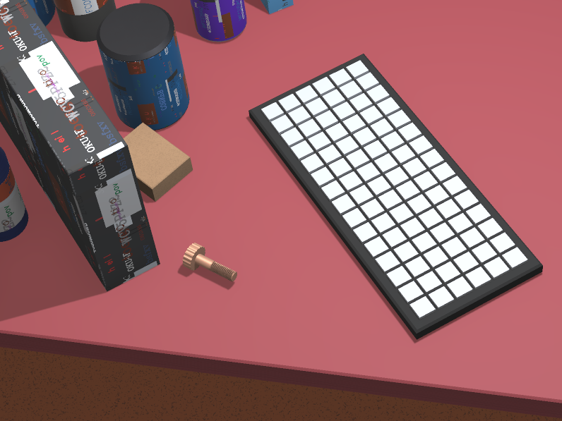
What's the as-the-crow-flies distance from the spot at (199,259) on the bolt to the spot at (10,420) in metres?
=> 0.91 m
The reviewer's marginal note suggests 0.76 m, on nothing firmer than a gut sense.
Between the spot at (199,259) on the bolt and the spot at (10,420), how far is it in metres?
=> 0.91 m
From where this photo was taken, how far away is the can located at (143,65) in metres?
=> 1.45 m
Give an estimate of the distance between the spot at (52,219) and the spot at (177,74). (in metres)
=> 0.18 m
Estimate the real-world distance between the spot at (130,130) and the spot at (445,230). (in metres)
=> 0.33 m
